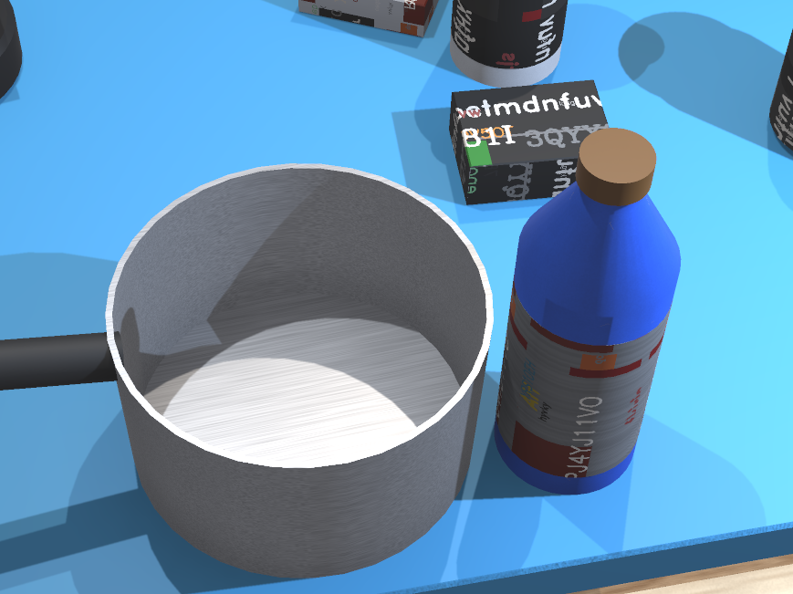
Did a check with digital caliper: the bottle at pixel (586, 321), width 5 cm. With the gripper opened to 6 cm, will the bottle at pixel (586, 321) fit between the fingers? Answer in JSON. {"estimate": true}
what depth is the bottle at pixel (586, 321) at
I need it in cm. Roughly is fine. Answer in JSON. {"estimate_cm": 51}
